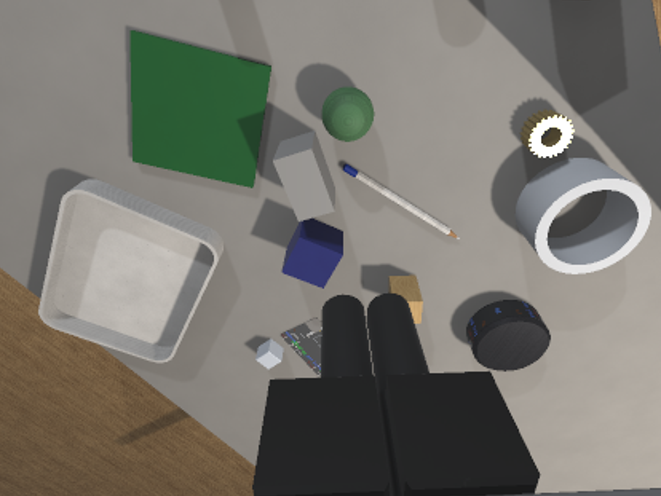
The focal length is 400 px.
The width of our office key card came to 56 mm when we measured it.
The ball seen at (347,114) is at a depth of 305 mm.
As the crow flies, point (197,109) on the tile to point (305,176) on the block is 111 mm.
